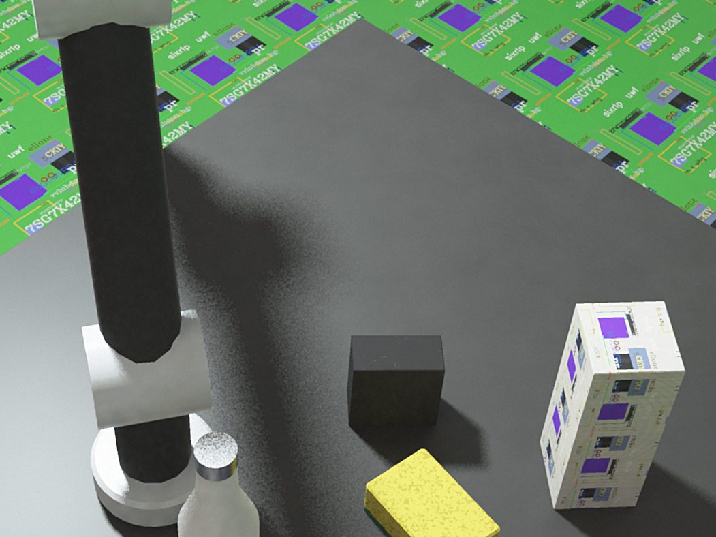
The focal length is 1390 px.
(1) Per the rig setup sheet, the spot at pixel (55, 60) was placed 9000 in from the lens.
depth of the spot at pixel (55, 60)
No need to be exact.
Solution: About 118 in, going by the photo. Is 9000 in a typo?
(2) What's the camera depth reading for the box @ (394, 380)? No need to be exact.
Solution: About 48 in
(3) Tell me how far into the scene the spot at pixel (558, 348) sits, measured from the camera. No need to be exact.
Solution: About 52 in
